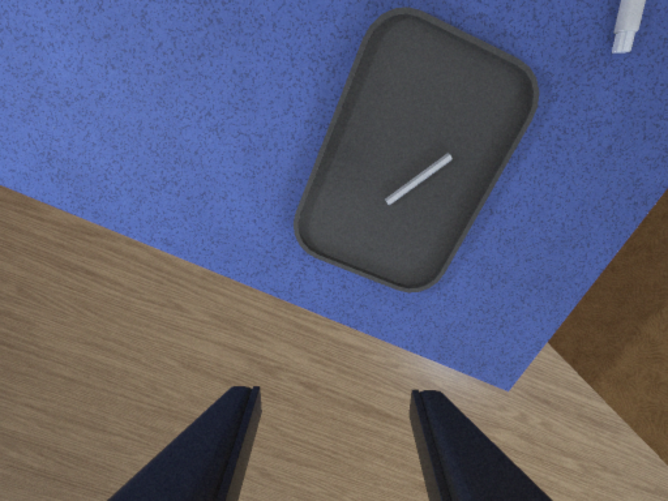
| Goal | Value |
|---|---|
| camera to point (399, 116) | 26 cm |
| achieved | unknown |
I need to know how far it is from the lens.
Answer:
roughly 32.5 cm
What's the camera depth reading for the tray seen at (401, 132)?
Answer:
roughly 33 cm
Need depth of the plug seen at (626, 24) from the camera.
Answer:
roughly 29 cm
